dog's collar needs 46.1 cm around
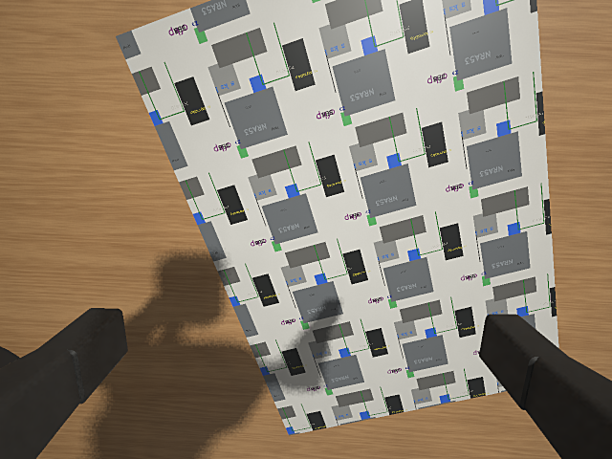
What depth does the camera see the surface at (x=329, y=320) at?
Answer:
Depth: 23.1 cm.
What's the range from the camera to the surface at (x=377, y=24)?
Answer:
Looks like 17.1 cm.
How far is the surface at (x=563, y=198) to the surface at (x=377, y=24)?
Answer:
About 14.9 cm, straight-line.
